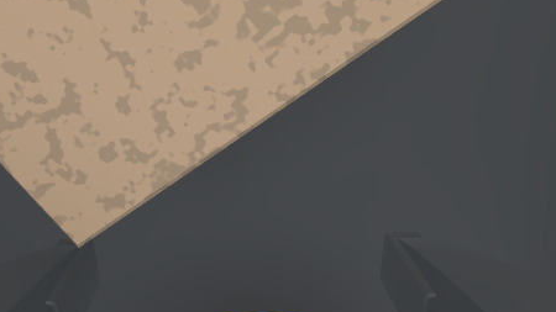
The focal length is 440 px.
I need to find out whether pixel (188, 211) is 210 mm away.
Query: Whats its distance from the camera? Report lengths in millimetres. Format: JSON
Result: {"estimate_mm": 144}
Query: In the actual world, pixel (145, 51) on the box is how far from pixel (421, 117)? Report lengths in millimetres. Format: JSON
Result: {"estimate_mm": 96}
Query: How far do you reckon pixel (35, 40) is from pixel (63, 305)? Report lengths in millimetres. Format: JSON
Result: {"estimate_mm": 52}
